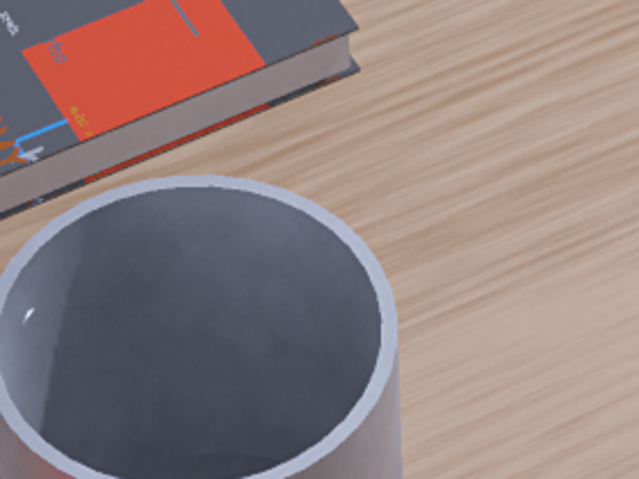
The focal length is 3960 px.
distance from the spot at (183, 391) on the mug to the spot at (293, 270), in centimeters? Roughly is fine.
5 centimetres
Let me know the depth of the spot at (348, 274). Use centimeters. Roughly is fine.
78 centimetres
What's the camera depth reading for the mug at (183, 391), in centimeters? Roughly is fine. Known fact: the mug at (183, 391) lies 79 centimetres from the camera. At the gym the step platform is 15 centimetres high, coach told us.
79 centimetres
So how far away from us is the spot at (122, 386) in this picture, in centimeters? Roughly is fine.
78 centimetres
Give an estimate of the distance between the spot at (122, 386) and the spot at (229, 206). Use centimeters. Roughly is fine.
5 centimetres
